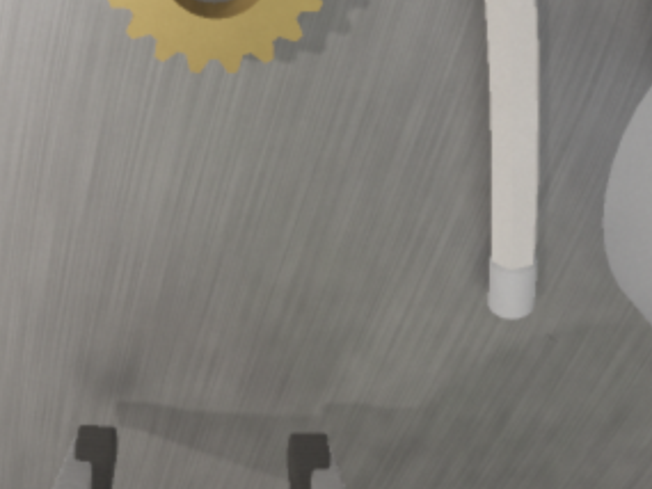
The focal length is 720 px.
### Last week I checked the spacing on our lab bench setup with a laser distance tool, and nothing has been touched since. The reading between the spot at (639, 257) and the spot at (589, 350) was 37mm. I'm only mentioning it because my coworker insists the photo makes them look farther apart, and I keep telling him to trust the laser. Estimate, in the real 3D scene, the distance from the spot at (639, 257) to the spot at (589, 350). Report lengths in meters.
0.037 m.

